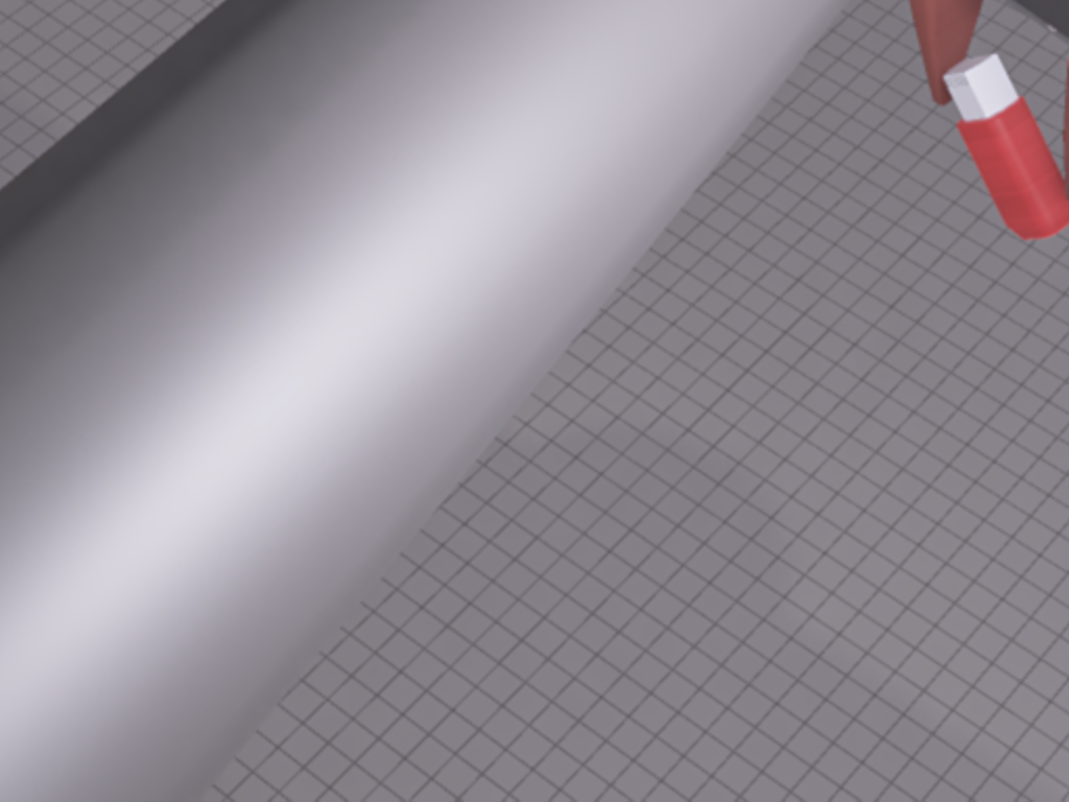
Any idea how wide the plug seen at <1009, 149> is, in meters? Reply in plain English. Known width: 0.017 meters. In reality, the plug seen at <1009, 149> is 0.017 meters wide.
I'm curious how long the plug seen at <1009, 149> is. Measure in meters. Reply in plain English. The longest visible dimension of the plug seen at <1009, 149> is 0.045 meters.
